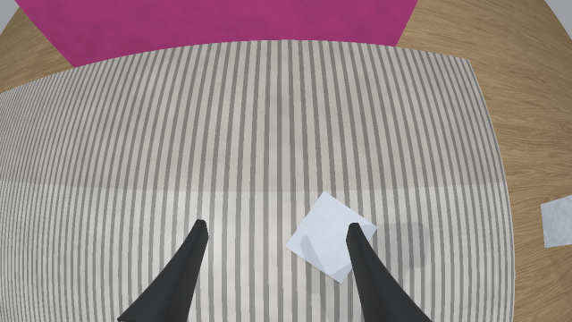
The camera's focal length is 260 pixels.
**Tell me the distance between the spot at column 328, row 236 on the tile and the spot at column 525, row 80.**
245.2 cm

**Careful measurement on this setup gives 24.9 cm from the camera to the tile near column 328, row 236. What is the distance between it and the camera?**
24.9 cm

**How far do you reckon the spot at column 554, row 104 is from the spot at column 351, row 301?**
275.9 cm

